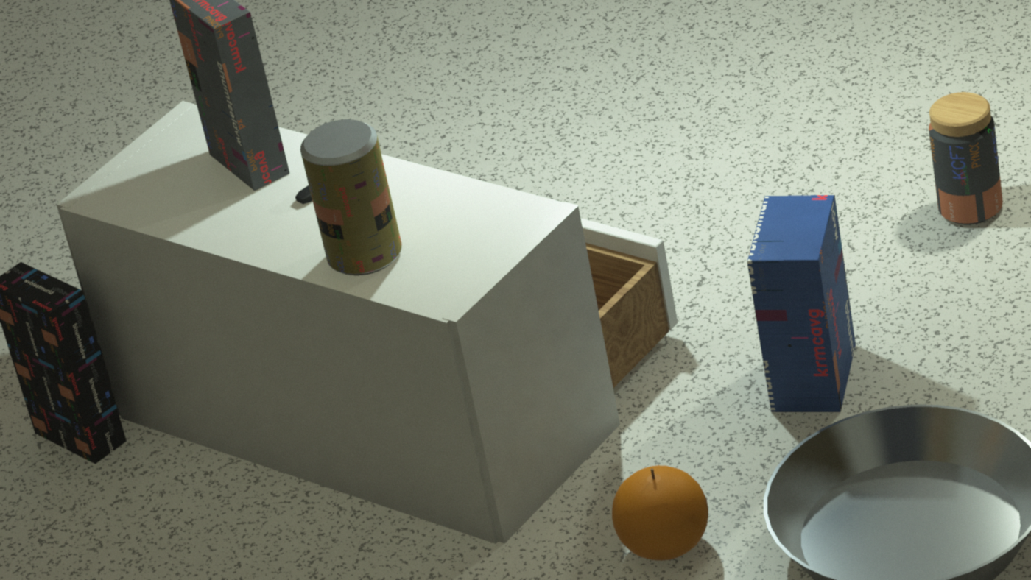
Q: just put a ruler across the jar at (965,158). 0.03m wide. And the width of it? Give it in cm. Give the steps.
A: True span ~ 3.0 cm (given)
So the width is 3.0 cm.
